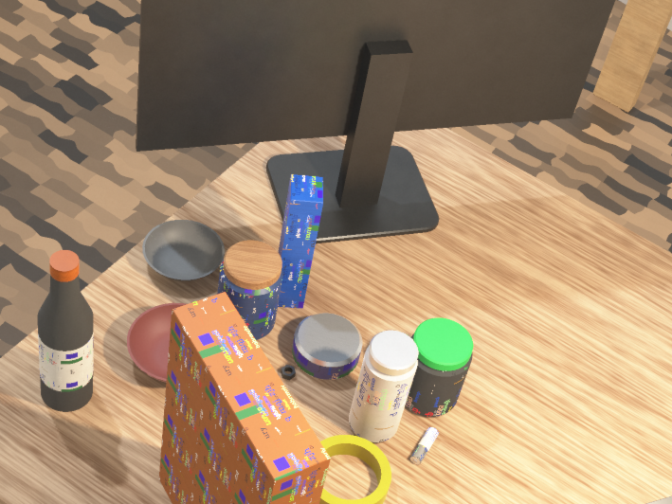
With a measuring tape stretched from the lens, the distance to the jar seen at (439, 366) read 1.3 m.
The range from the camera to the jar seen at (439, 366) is 1.3 m.
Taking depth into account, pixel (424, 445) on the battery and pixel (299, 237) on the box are 0.26 m apart.
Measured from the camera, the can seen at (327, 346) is 1.37 m away.
